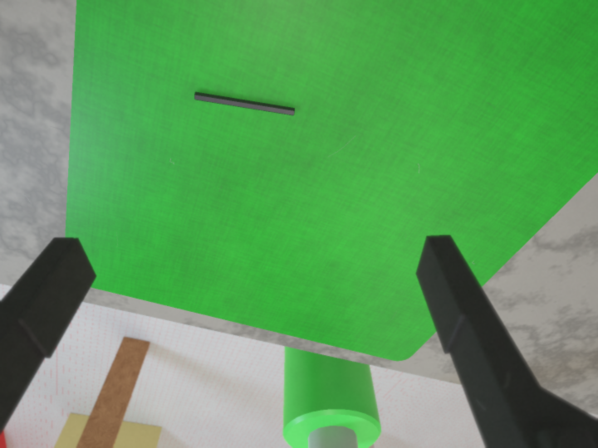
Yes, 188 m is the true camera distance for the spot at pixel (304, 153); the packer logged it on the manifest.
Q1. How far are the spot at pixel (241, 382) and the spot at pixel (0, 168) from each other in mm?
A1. They're about 1824 mm apart.

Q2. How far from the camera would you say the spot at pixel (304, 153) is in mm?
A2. It looks closer to 188 mm, so I'd double-check that 188 m.

